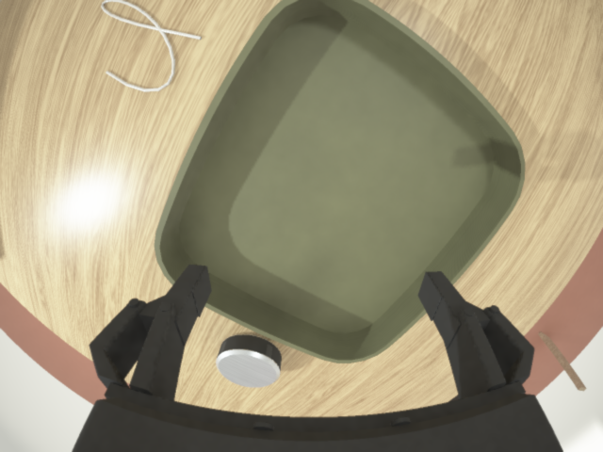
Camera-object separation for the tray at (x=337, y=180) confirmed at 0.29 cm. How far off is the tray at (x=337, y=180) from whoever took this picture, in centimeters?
Roughly 23.3 cm. The 0.29 cm figure must have the wrong number or unit.
